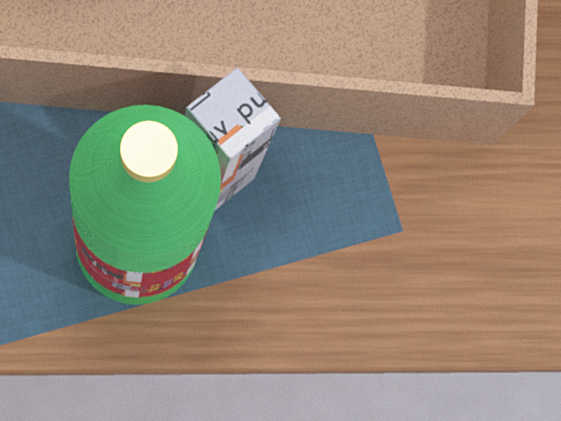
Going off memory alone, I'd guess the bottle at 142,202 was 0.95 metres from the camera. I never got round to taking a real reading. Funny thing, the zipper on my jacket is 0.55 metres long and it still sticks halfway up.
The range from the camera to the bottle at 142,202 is 0.915 metres.
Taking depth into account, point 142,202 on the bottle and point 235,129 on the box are 0.122 metres apart.
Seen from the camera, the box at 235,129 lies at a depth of 1.017 metres.
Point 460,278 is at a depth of 1.208 metres.
